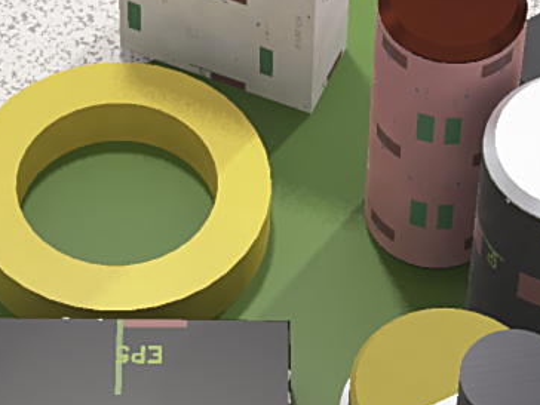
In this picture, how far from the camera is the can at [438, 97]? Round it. 1.3 m
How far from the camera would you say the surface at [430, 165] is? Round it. 1.3 m
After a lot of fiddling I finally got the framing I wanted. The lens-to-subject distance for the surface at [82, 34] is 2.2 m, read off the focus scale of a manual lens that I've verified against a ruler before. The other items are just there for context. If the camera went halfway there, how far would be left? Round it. 1.1 m
